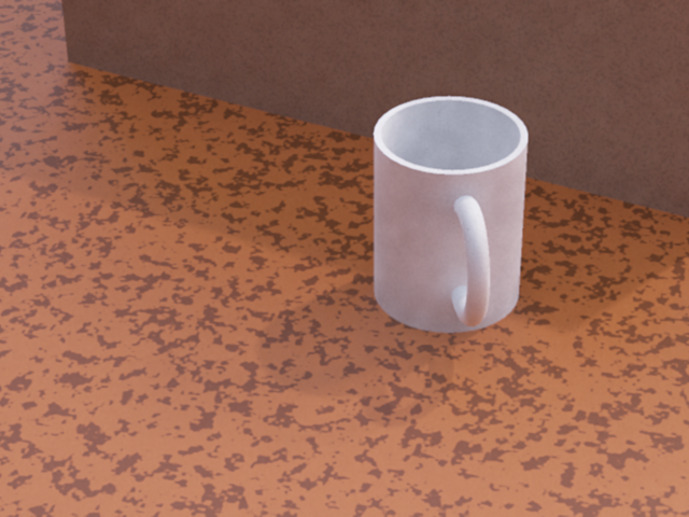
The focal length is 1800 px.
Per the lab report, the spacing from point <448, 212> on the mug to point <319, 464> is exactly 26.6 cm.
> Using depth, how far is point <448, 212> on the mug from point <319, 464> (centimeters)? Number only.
26.6
